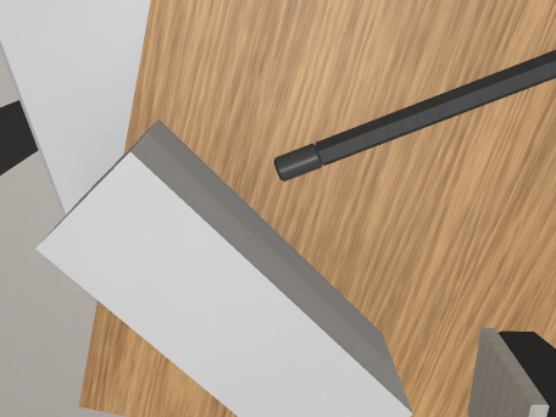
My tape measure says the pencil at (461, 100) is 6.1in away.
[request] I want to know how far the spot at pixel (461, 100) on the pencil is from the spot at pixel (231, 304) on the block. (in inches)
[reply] 3.3
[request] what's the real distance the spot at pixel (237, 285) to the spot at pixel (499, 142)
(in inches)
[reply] 3.6
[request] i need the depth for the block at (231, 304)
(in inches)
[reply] 5.5
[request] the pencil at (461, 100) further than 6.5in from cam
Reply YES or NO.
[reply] NO
